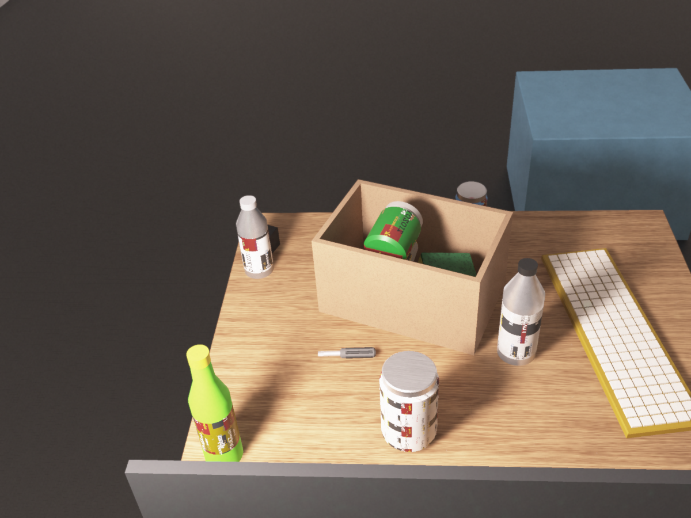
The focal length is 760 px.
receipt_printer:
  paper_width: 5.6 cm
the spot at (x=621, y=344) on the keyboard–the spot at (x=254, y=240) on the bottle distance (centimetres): 68.4
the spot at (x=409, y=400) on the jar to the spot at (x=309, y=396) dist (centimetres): 23.4
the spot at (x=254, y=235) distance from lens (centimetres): 143.1
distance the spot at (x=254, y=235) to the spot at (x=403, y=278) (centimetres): 32.2
